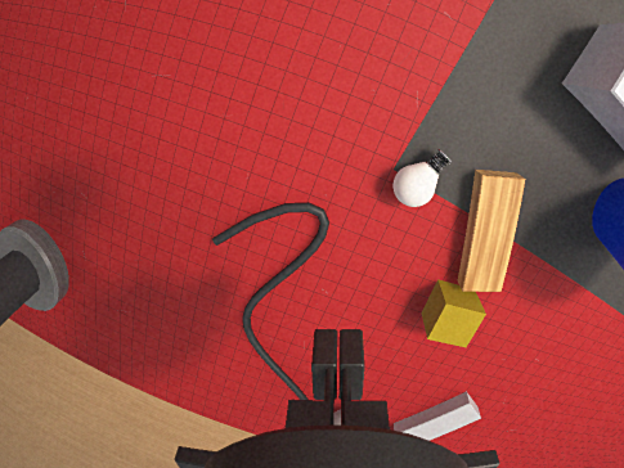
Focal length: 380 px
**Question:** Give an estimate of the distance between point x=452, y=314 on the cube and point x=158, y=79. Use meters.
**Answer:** approximately 0.252 m

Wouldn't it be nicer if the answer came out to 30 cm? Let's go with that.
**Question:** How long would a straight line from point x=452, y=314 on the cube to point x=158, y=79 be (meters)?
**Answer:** approximately 0.252 m

